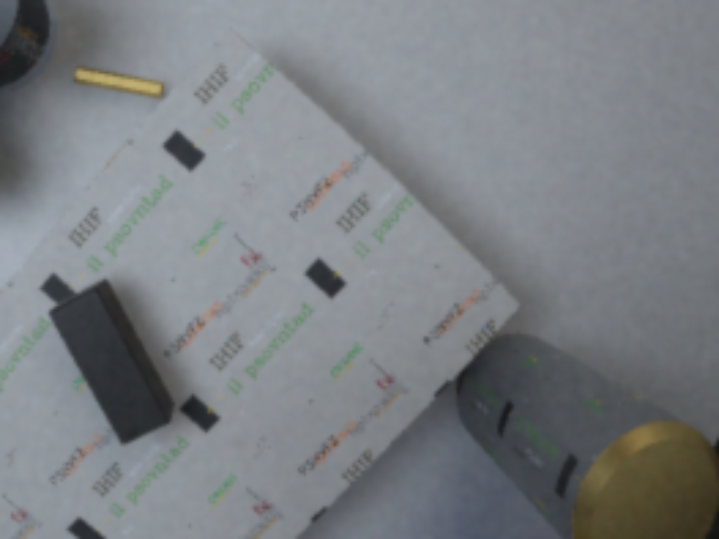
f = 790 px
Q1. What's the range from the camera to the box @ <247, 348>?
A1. 269 millimetres

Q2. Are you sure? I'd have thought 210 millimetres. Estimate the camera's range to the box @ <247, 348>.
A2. 269 millimetres

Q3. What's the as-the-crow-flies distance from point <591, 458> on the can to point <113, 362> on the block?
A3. 150 millimetres

